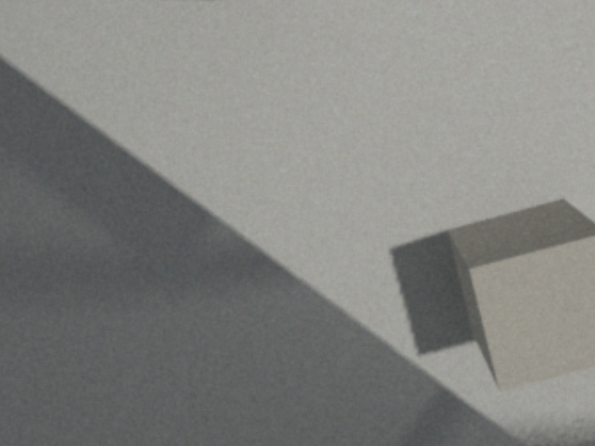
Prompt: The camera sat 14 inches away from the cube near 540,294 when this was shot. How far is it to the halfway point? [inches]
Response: Going by the figure you gave, it's 7 inches.

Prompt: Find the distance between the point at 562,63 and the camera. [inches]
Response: The z-distance from the camera to the point at 562,63 is 15 inches.

